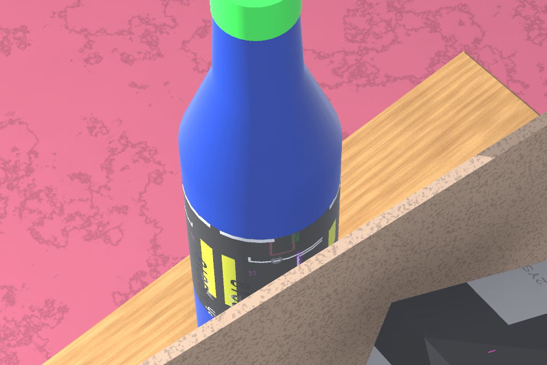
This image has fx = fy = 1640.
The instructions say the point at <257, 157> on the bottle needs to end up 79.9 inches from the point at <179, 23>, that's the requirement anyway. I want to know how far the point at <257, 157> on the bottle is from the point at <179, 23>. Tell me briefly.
About 57.2 inches.
